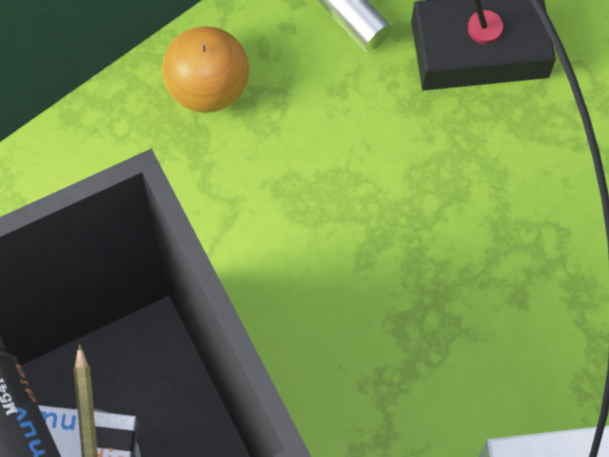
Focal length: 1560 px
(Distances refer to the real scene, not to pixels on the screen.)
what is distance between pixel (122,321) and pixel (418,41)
roughly 11.6 in
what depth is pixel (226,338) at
roughly 33.1 in
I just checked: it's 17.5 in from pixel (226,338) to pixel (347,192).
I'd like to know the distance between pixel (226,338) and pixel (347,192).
17.5 in
